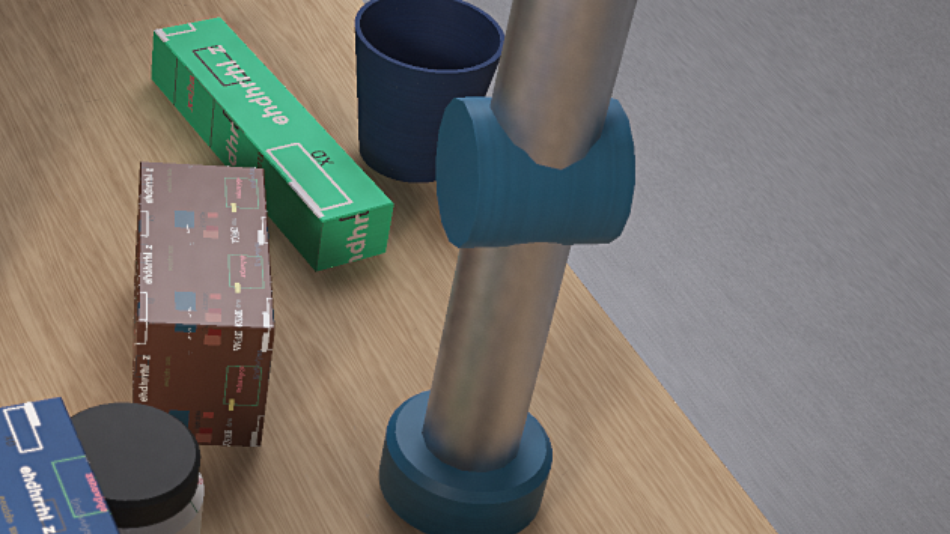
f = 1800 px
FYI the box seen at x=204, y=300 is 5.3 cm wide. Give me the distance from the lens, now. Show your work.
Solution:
Physical size = 5.3 cm (from the question)
Edge pixels: (134, 302), (274, 305)
Size in the image = sqrt((274 - 134)^2 + (305 - 302)^2) = 140 px
Distance = focal length * physical size / size in the image = 1800 * 5.3 / 140 = 68.1 cm
